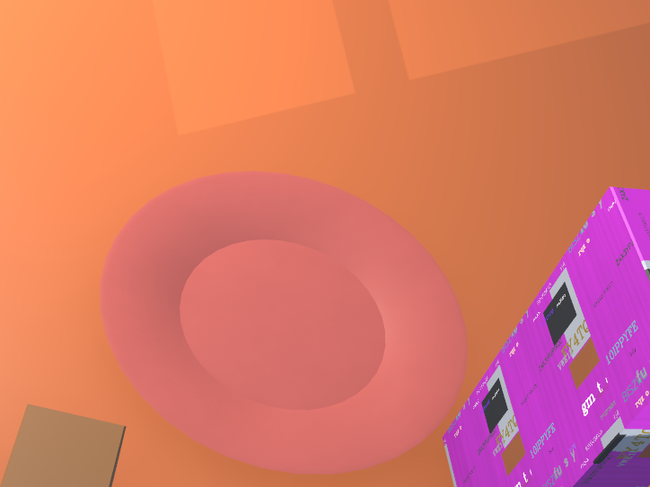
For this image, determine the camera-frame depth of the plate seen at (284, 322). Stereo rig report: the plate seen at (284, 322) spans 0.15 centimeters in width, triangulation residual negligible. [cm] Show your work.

0.15 centimeters can't be right, so I'll go by the picture.
Physical size ≈ 20.0 cm
Opposite edges: (104, 263), (462, 382)
Size in the image = √((462 − 104)² + (382 − 263)²) = 377 px
Focal length ≈ 1070 px
Depth = focal length × physical size ÷ size in the image = 1070 × 20.0 ÷ 377 = 56.8 cm
